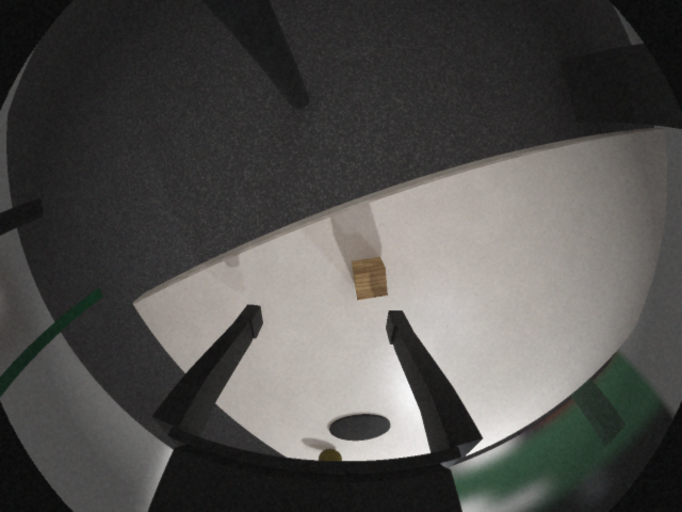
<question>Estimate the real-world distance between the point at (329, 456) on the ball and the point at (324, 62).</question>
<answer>124 cm</answer>
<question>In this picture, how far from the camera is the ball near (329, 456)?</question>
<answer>29 cm</answer>
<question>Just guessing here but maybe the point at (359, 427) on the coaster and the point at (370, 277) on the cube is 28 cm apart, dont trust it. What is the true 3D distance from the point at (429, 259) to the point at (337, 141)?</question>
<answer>84 cm</answer>
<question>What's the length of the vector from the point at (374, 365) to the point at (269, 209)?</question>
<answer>88 cm</answer>
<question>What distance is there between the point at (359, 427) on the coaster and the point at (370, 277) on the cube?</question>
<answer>27 cm</answer>
